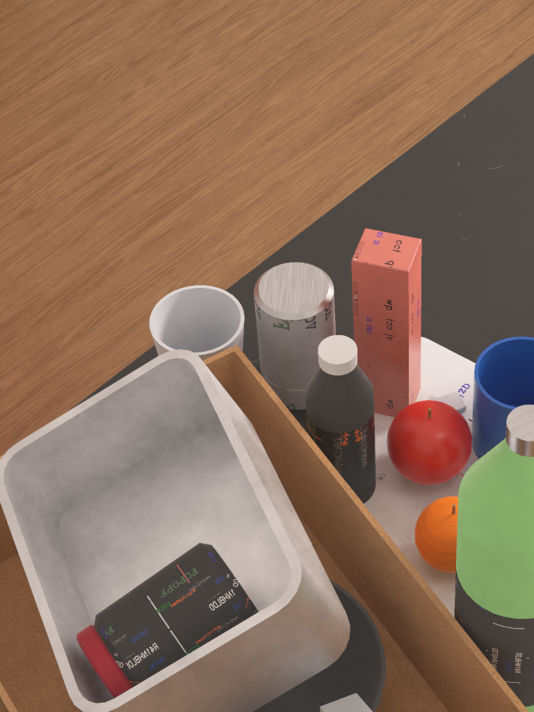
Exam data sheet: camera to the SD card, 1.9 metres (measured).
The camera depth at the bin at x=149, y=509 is 1.43 metres.
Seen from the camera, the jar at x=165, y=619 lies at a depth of 1.27 metres.
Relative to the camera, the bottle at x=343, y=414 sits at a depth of 1.44 metres.
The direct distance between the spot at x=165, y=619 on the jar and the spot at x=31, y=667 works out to 0.22 metres.
